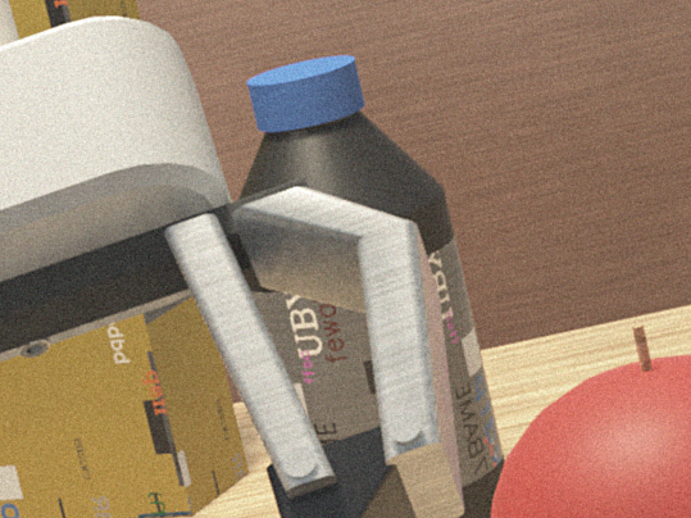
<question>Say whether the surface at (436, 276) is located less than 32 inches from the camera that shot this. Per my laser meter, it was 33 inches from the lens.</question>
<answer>No</answer>
